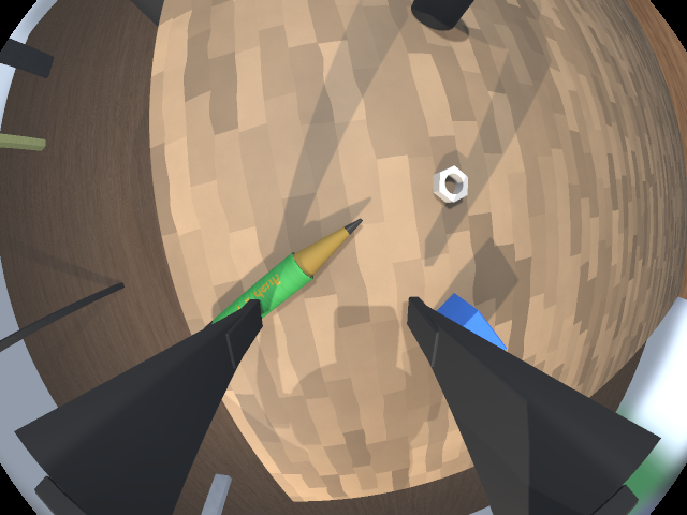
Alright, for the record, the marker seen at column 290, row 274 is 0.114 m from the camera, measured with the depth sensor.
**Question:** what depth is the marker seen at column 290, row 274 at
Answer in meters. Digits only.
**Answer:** 0.114

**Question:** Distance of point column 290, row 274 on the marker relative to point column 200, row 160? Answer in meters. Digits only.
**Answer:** 0.083

